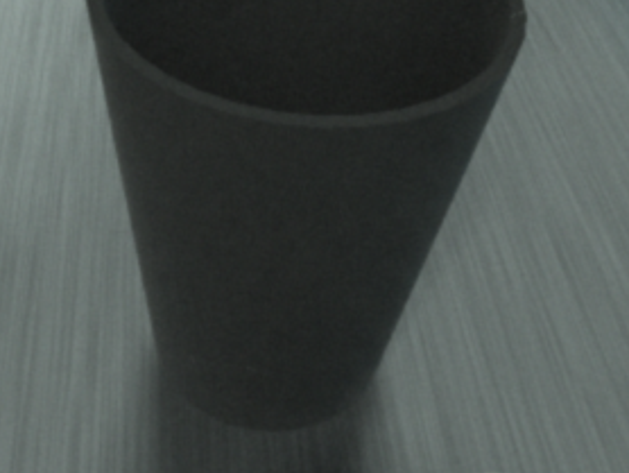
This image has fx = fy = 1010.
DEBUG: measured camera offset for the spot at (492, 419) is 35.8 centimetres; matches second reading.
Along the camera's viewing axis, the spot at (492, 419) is 35.8 centimetres out.
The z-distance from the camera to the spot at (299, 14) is 33.1 centimetres.
